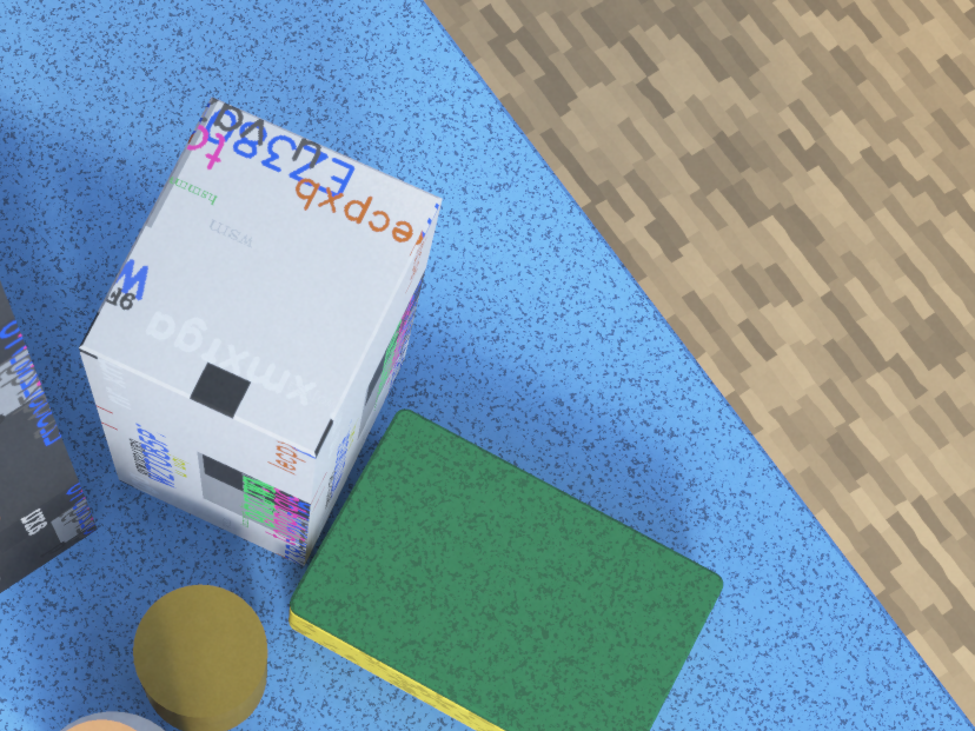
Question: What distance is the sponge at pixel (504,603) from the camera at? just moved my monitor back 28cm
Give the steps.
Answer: Real span ≈ 10.8 cm
Edges: (338, 514), (669, 691)
Apparent span = √((669 − 338)² + (691 − 514)²) = 375 px
Focal length ≈ 1800 px
Distance from the camera = focal length × real span ÷ apparent span = 1800 × 10.8 ÷ 375 = 51.8 cm
